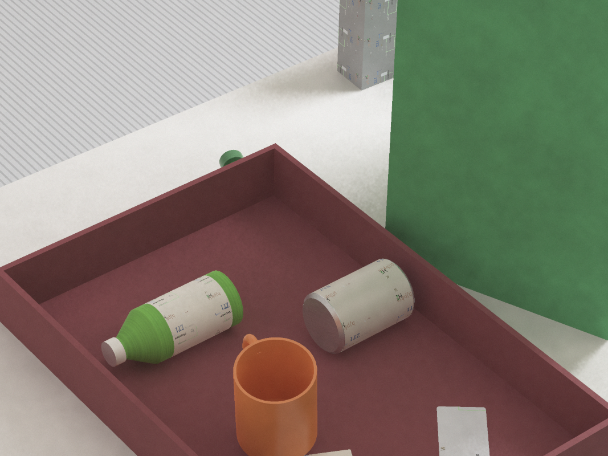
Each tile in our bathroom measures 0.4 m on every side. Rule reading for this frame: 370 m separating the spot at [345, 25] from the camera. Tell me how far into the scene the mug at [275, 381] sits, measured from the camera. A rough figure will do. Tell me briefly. 2.4 m or so.
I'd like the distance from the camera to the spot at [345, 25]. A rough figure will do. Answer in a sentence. I think there's been a mix-up: it looks like 2.9 m, not 370 m.
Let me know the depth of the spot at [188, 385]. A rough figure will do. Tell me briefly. About 2.5 m.
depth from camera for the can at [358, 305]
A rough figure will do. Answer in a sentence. It's 2.5 m away.
